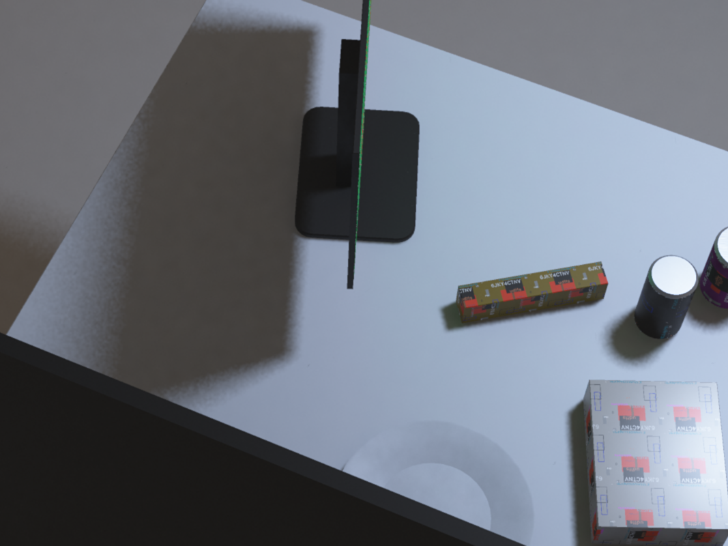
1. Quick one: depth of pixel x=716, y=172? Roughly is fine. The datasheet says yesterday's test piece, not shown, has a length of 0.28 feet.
about 8 feet
